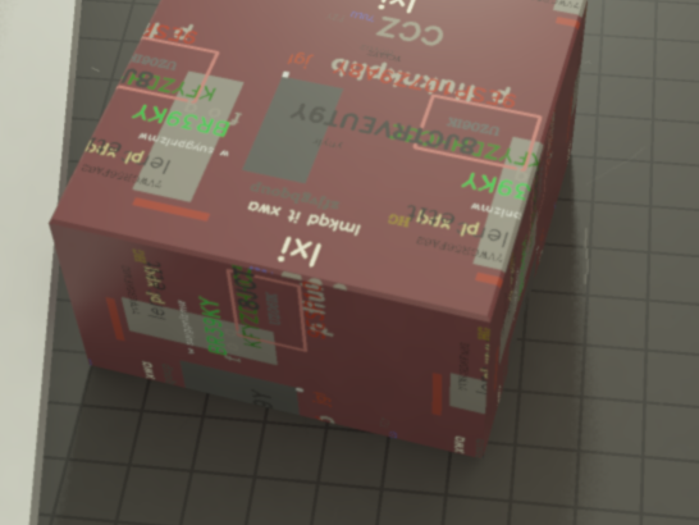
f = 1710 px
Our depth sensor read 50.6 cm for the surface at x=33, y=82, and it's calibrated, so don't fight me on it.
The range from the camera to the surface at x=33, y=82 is 50.6 cm.
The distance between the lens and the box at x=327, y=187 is 40.9 cm.
